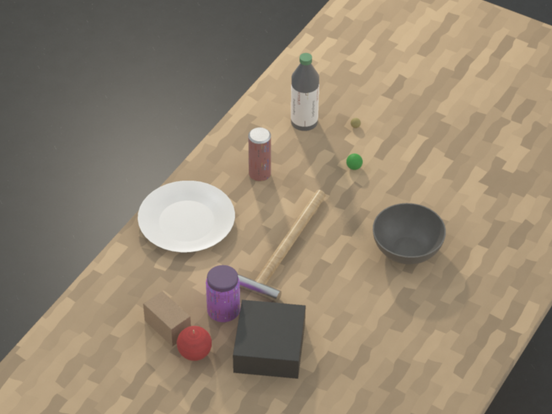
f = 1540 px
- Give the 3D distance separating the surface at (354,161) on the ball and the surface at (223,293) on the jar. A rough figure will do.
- 55 cm
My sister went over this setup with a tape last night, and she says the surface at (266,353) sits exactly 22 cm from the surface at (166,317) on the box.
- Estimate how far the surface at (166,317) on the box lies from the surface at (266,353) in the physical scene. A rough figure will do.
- 22 cm
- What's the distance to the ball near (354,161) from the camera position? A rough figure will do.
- 341 cm
